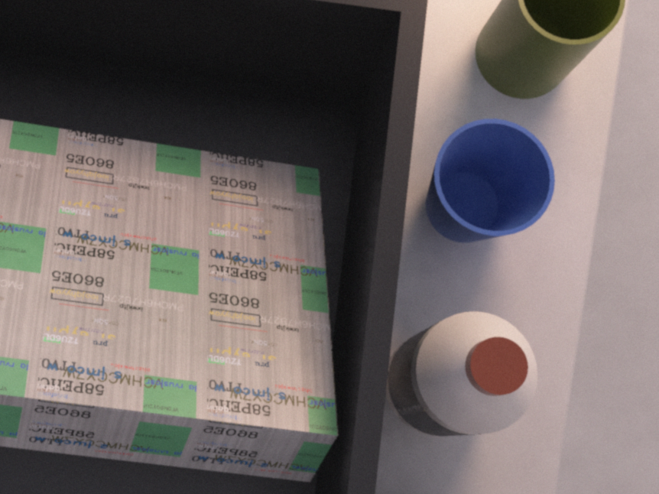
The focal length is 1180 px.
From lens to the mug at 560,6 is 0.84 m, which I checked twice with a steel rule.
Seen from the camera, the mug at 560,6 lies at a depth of 0.84 m.
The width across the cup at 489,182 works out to 0.08 m.
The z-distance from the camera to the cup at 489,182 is 0.84 m.
